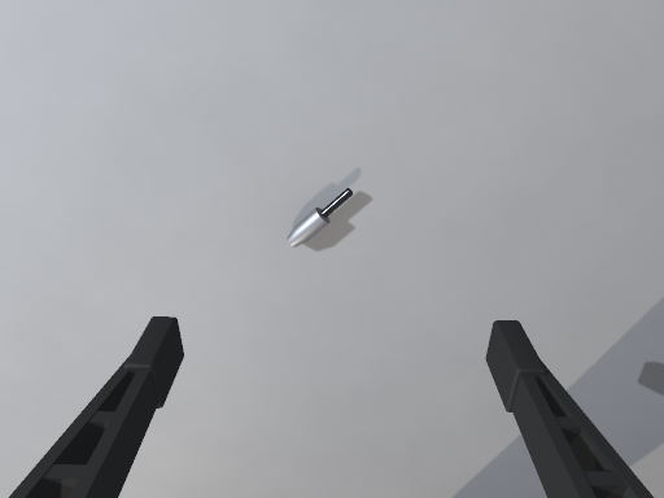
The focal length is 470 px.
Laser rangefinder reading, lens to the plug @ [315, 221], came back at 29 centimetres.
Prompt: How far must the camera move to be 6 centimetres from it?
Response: Going by the figure you gave, it's 23 centimetres.

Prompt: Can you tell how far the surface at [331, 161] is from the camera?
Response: 28.4 centimetres.

